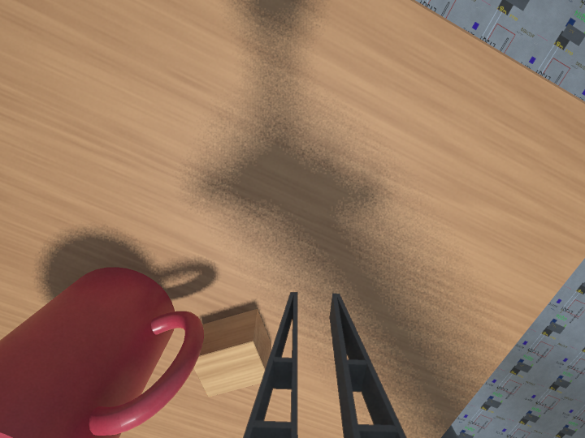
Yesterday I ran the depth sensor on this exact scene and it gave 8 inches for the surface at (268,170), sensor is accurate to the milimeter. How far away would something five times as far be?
40 inches
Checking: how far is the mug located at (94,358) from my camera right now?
6 inches
